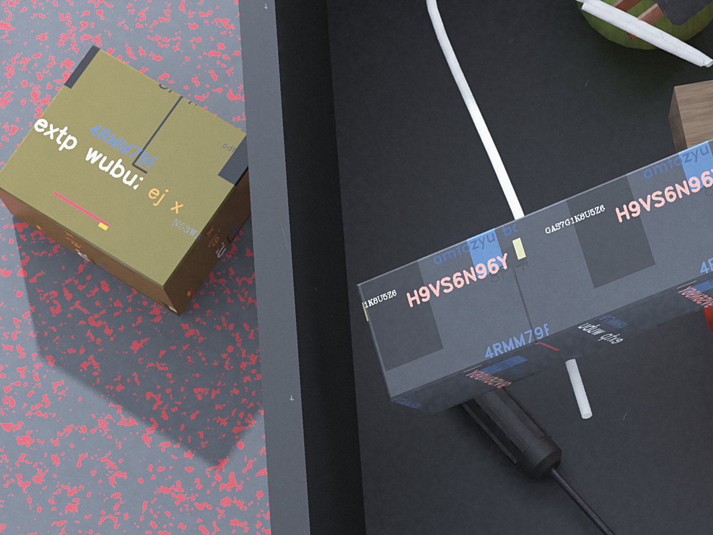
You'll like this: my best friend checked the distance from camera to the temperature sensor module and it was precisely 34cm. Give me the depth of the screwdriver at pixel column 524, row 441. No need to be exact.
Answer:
The camera sees the screwdriver at pixel column 524, row 441 at a depth of 98cm.
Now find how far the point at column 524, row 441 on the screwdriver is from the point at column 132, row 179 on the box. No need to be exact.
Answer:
As the crow flies, the point at column 132, row 179 on the box to the point at column 524, row 441 on the screwdriver is 19cm.
